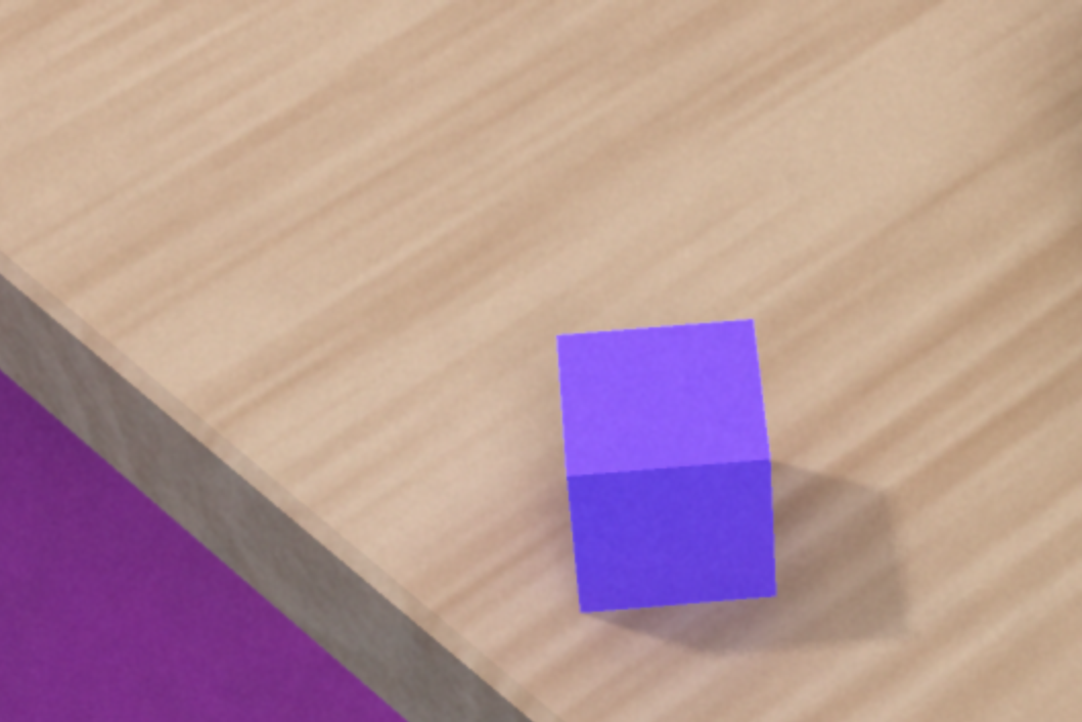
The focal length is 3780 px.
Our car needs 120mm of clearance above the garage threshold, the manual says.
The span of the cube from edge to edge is 27mm.
